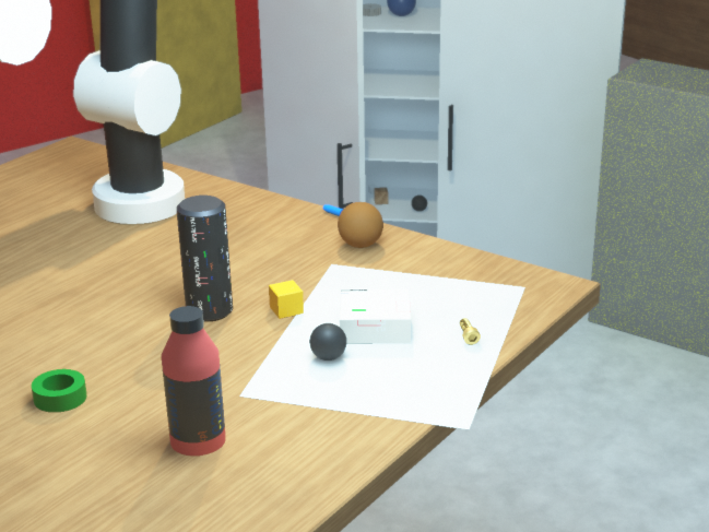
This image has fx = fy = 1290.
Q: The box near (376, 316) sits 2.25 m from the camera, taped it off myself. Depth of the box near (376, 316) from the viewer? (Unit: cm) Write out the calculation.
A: Depth = 225.0 cm (from the question)
There's nothing to calculate: the depth is 225.0 cm.
